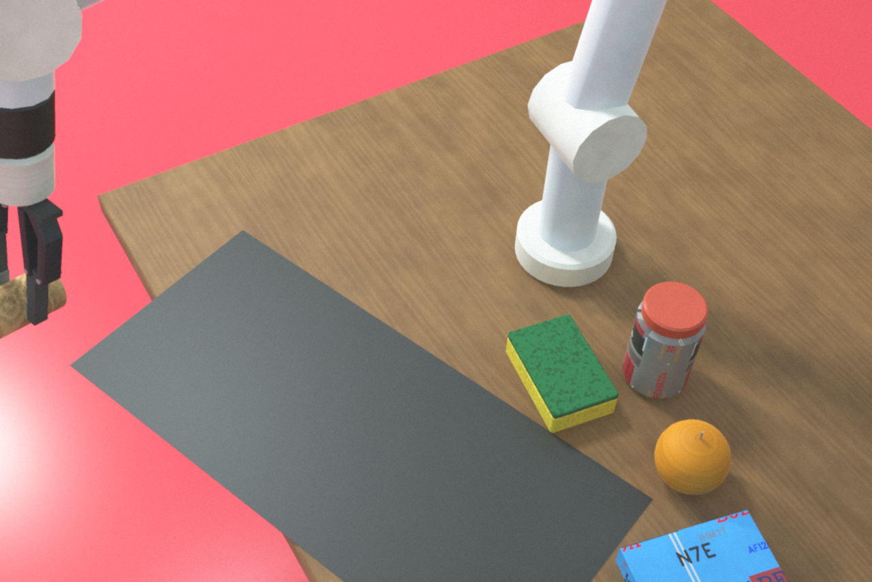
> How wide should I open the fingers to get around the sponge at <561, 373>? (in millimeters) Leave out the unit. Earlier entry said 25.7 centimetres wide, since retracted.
74
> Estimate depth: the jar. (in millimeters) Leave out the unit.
1000
